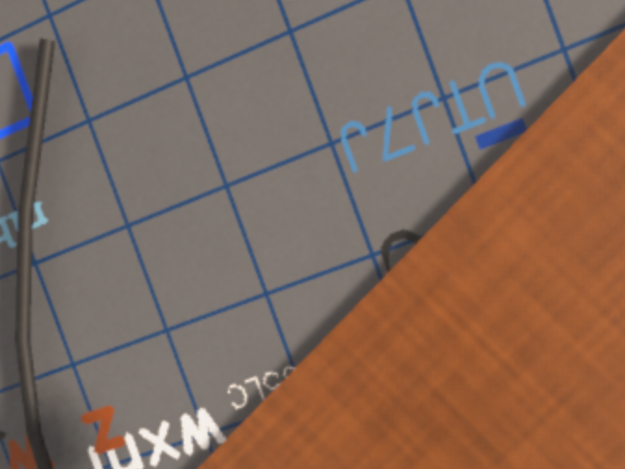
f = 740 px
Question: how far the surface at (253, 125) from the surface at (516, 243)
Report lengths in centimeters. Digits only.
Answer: 6.4

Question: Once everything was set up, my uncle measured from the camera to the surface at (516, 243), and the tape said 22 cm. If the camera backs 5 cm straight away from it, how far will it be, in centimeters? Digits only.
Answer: 27

